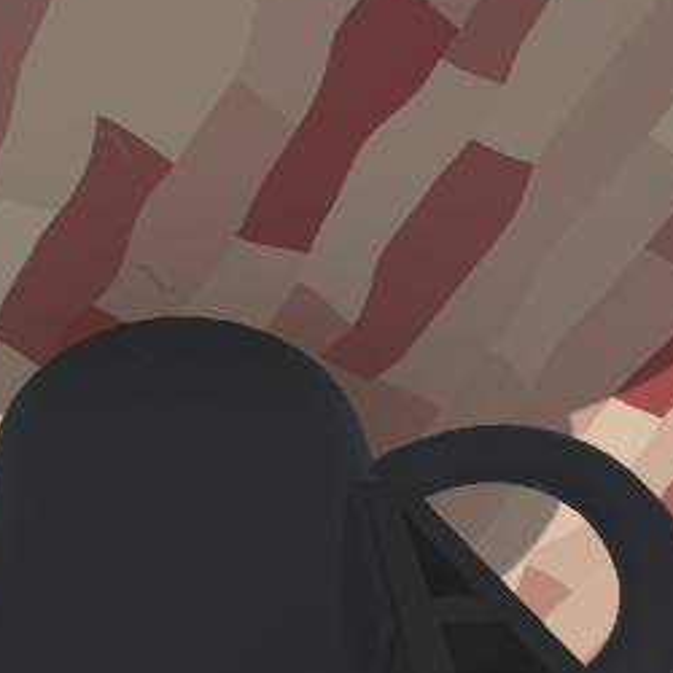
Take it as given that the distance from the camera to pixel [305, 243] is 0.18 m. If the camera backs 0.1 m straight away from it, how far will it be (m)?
0.28 m

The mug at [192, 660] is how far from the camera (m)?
0.105 m

